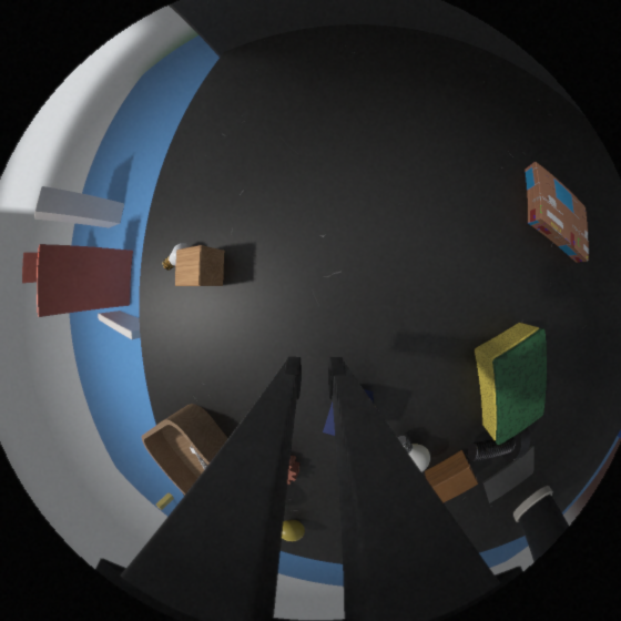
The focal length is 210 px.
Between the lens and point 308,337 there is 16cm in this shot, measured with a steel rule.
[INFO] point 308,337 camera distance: 16cm.
